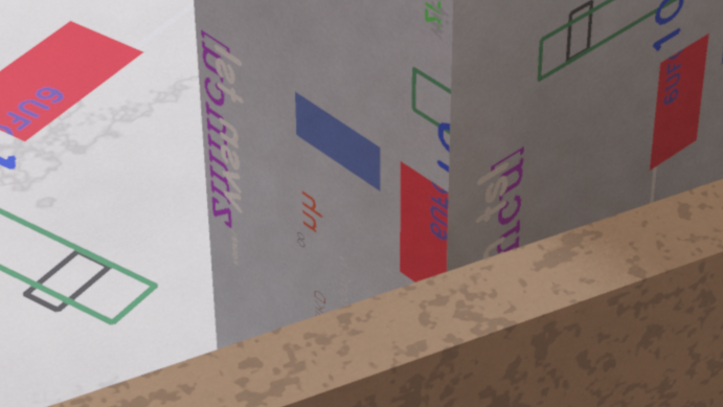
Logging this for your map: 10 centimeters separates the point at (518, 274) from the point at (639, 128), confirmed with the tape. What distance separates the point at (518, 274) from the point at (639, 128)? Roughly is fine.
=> 10 centimeters
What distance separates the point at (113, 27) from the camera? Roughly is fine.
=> 55 centimeters
